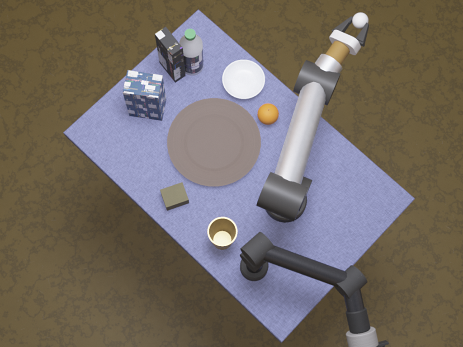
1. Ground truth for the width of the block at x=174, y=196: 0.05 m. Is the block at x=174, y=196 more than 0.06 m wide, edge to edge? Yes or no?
no
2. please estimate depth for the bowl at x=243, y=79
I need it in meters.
approximately 1.81 m
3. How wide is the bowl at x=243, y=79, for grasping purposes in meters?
approximately 0.09 m
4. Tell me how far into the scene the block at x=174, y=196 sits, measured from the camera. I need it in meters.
approximately 1.7 m
